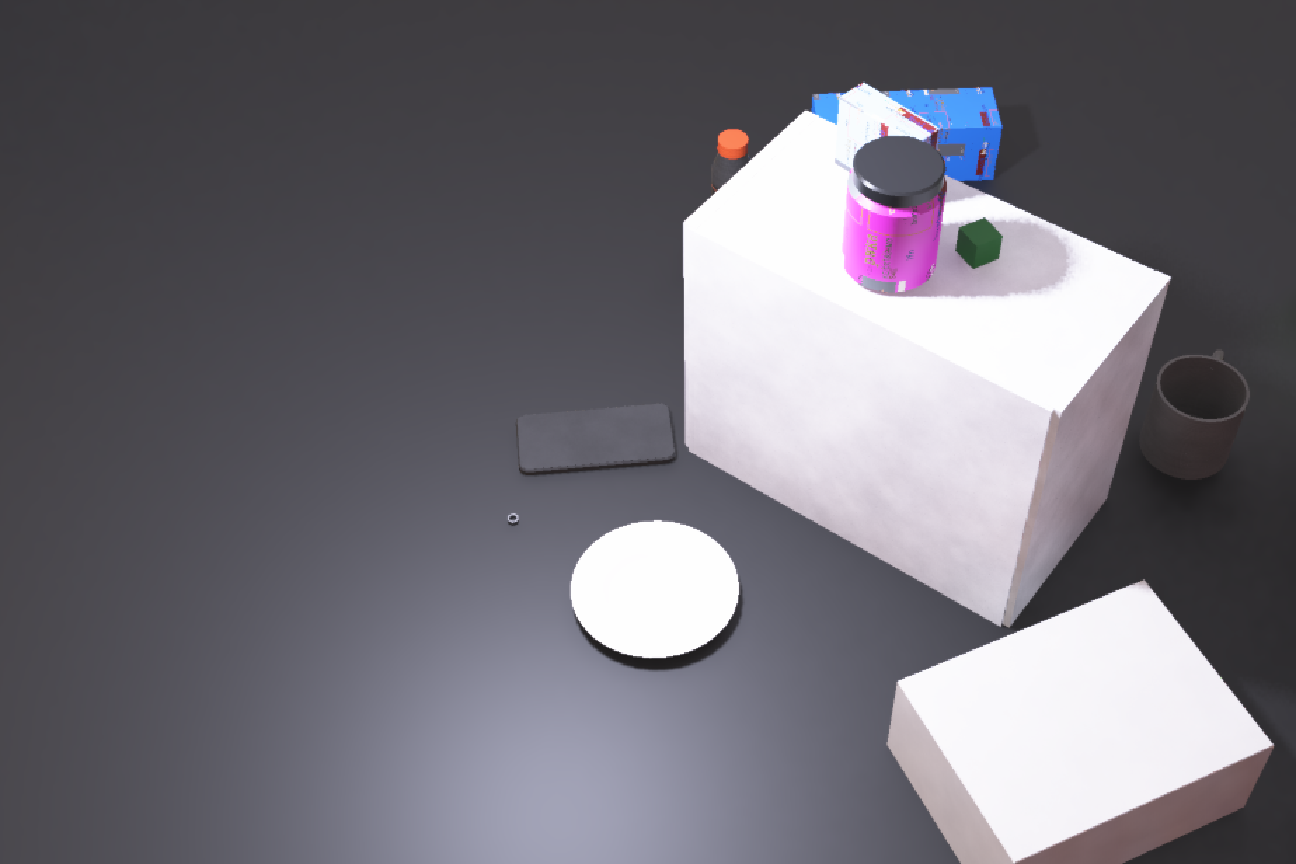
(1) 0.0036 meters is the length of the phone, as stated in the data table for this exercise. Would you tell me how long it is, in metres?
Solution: It looks closer to 0.15 meters, so I'd double-check that 0.0036 meters.
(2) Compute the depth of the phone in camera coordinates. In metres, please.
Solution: About 1.64 meters.
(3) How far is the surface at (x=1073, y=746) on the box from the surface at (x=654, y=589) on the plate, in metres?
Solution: About 0.4 meters.
